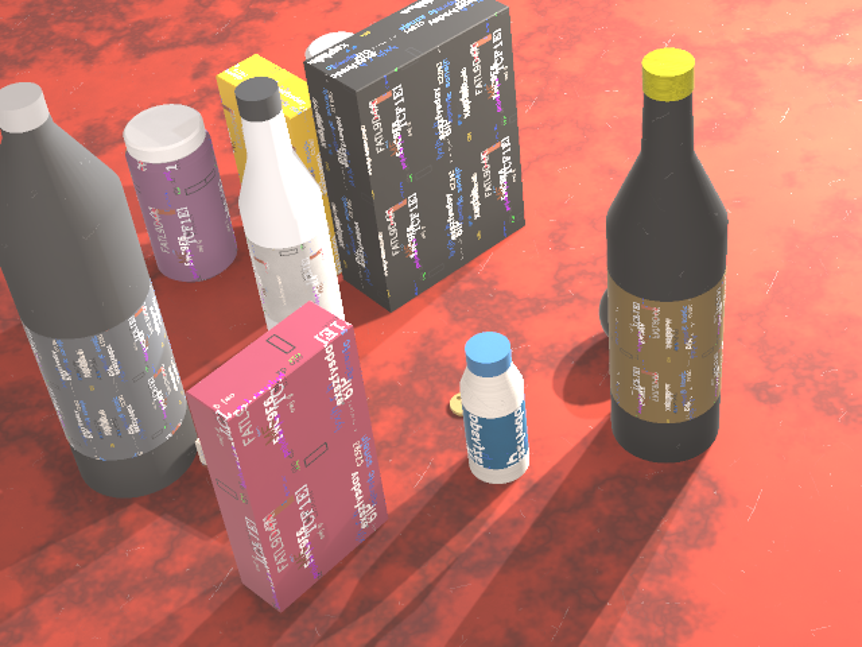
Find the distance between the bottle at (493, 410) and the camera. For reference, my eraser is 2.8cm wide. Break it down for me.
Physical size ≈ 4.1 cm
Edges: (463, 410), (524, 404)
Apparent size = √((524 - 463)² + (410 - 404)²) = 61 px
Focal length ≈ 1470 px
Depth = focal length × physical size / apparent size = 1470 × 4.1 / 61 = 98.8 cm
